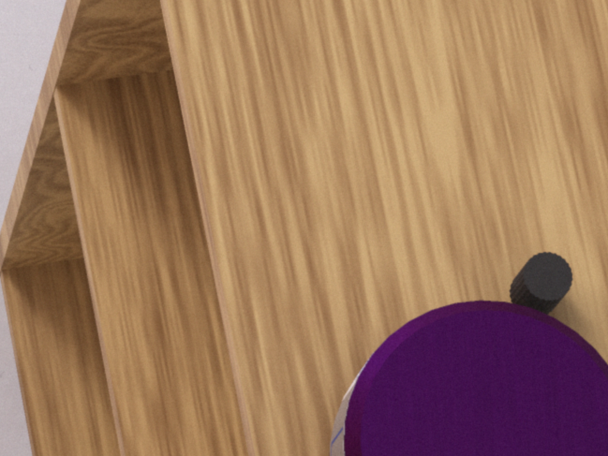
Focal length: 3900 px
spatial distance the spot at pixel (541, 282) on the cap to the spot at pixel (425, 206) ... 46 mm
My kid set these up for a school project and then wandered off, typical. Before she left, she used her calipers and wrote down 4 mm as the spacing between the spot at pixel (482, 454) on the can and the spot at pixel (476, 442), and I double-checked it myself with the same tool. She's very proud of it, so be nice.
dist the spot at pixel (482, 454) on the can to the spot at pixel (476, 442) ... 4 mm
